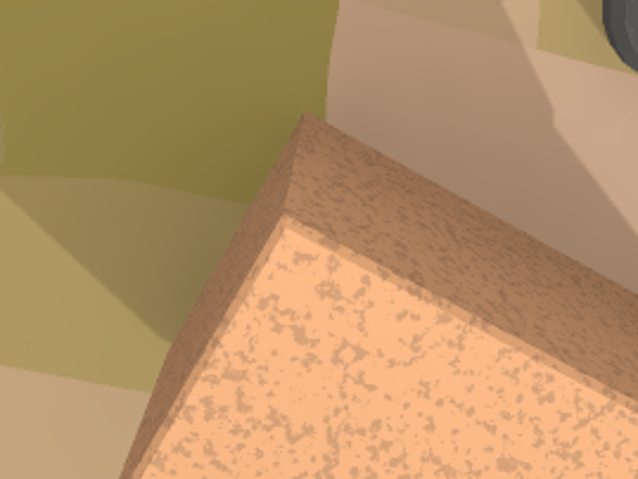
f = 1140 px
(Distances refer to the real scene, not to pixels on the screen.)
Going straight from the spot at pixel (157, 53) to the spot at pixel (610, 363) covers 0.069m.
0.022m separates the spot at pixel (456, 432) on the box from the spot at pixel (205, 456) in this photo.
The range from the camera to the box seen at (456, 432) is 0.1m.
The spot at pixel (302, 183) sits 0.106m from the camera.
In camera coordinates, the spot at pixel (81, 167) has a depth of 0.137m.
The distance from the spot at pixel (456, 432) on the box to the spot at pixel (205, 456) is 0.022m.
